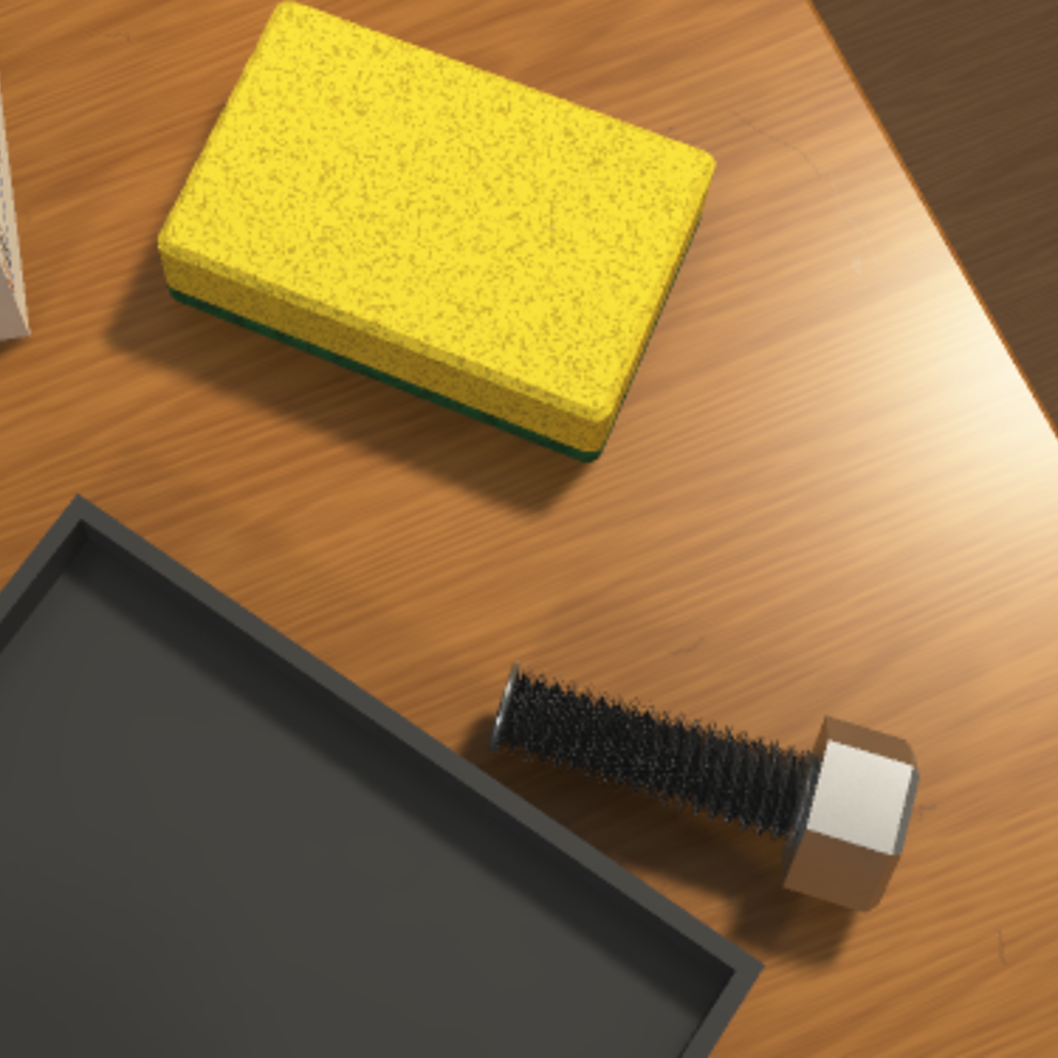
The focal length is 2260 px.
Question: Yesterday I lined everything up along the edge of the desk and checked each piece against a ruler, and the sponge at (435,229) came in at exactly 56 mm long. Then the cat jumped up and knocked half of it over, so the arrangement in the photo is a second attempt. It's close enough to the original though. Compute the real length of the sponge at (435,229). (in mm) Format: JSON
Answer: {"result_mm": 56}

